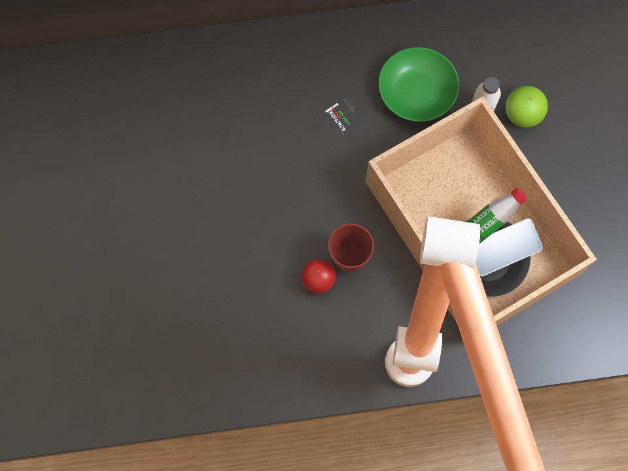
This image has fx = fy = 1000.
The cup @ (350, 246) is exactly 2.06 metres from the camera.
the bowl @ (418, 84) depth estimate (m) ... 2.16
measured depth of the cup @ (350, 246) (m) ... 2.06
